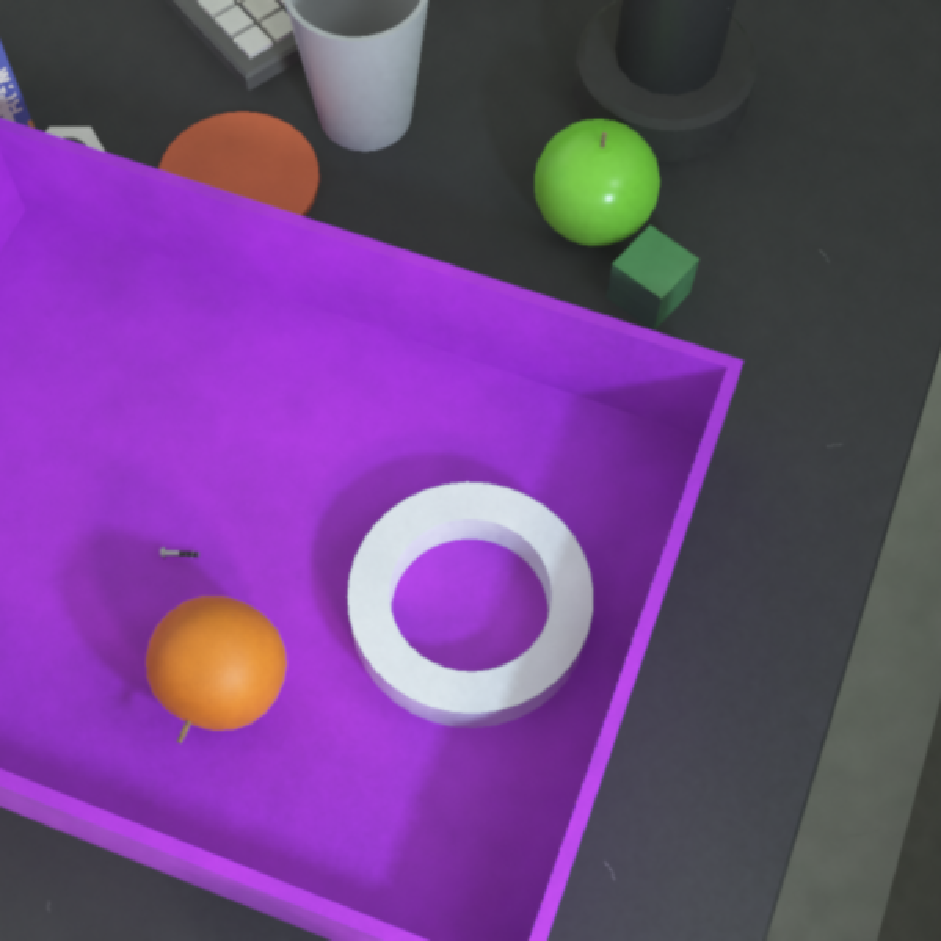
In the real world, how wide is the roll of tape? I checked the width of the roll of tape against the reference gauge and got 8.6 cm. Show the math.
Physical size = 8.6 cm (from the question)
So the width is 8.6 cm.
